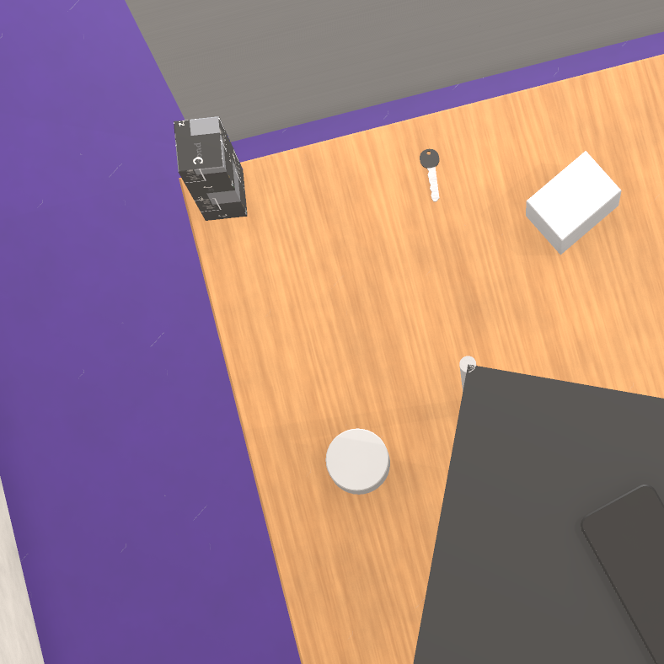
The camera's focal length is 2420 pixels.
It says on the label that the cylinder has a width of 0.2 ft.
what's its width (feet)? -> 0.2 ft
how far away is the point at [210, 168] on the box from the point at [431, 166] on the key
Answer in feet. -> 0.9 ft
